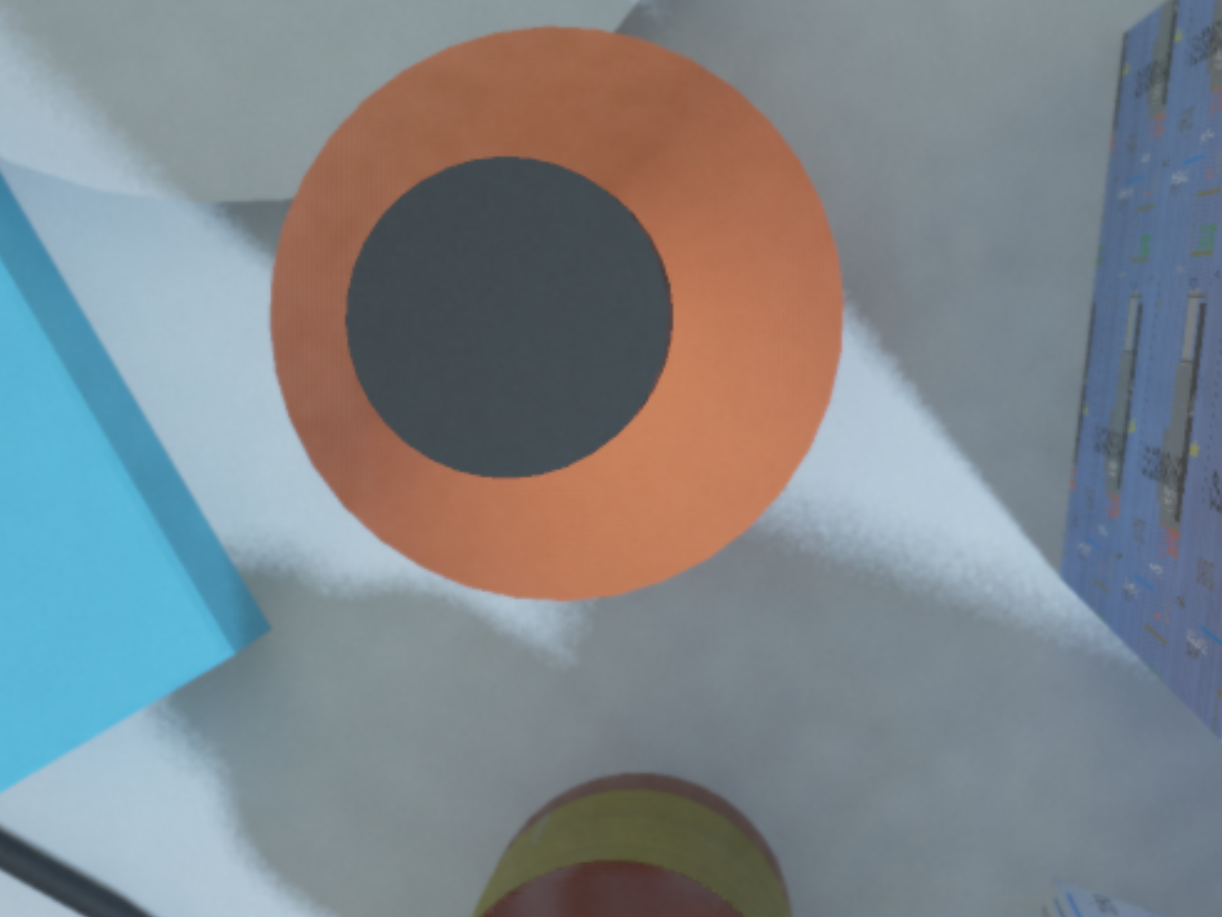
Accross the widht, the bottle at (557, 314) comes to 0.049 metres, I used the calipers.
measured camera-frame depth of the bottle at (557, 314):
0.186 metres
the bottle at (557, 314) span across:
0.049 metres
